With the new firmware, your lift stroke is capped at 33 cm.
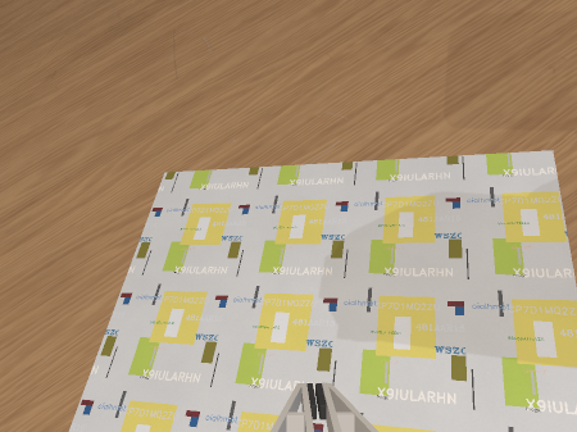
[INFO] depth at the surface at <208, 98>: 33.1 cm
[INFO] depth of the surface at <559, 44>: 27.4 cm
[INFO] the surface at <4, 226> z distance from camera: 31.3 cm
